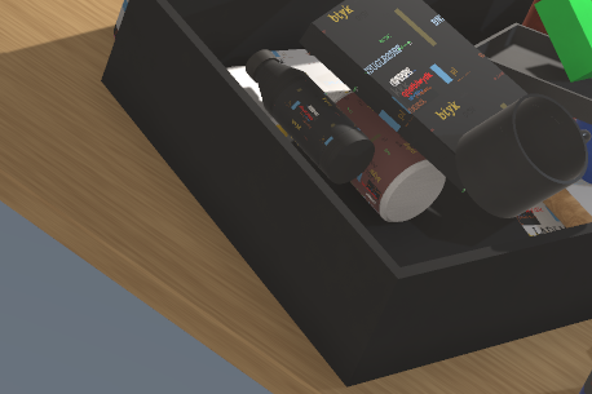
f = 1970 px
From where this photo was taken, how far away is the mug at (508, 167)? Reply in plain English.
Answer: Somewhere near 1.67 m.
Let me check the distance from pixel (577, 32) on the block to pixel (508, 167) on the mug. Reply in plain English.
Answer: ~0.28 m
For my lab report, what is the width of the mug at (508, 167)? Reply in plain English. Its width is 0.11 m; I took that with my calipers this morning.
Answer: 0.11 m
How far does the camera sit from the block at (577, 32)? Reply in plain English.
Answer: 1.84 m from the camera.
